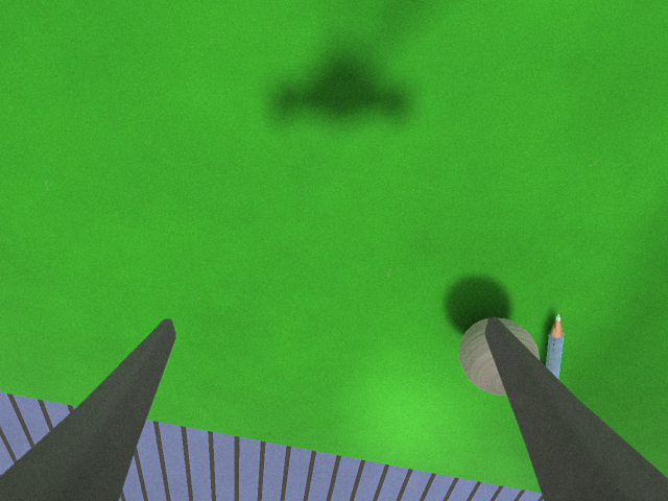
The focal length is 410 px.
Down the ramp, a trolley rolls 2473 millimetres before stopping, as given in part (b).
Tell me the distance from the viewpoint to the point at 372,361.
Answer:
294 millimetres.
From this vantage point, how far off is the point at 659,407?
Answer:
315 millimetres.
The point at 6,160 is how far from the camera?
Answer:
218 millimetres.
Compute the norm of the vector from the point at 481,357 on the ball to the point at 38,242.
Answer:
269 millimetres.
